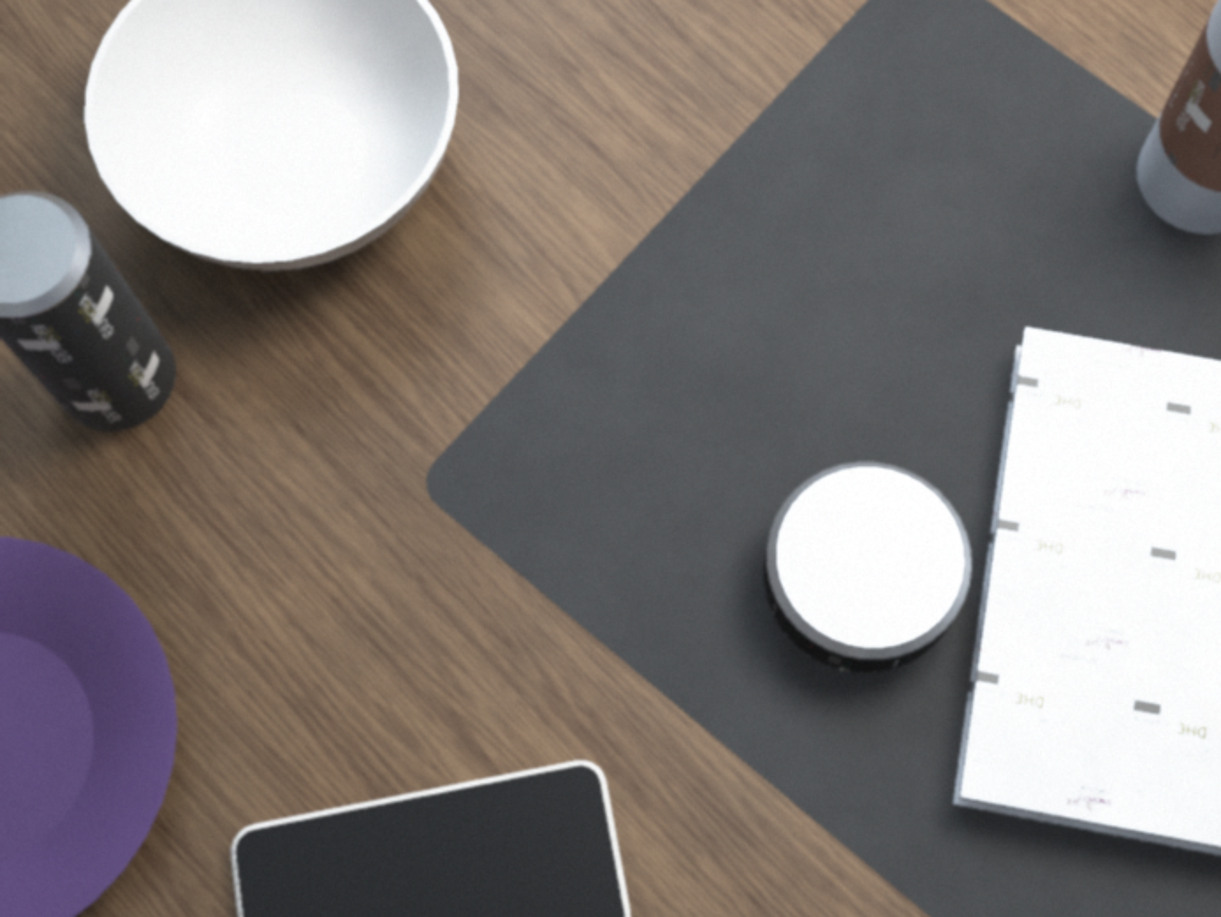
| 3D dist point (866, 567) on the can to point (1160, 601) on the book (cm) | 12.5 |
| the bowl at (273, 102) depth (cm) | 84.2 |
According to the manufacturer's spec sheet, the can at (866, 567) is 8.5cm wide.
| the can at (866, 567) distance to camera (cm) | 73.7 |
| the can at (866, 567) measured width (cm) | 8.5 |
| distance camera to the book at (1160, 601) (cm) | 74.7 |
